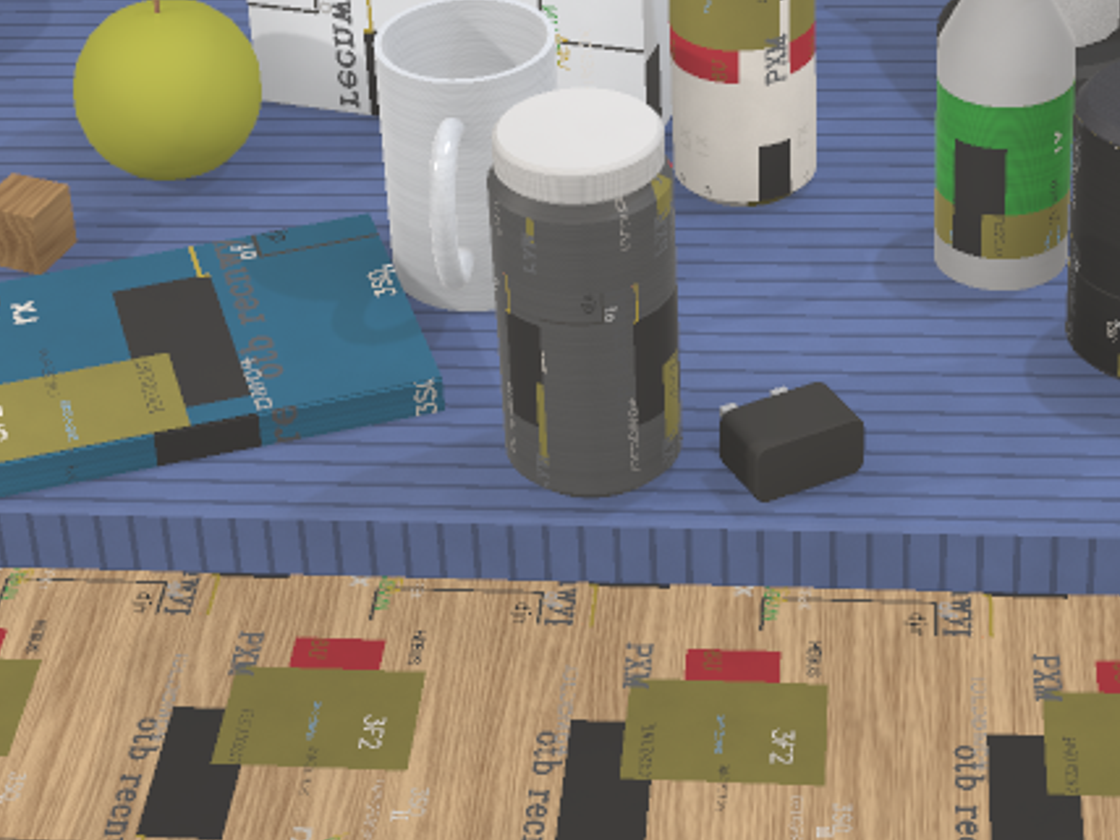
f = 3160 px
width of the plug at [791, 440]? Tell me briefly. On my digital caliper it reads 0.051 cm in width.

It looks closer to 0.051m, so I'd double-check that 0.051 cm.

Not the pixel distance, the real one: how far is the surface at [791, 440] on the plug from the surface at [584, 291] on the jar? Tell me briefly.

0.102m

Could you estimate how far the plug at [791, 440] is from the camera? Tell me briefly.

It's roughly 1.158m from the lens.

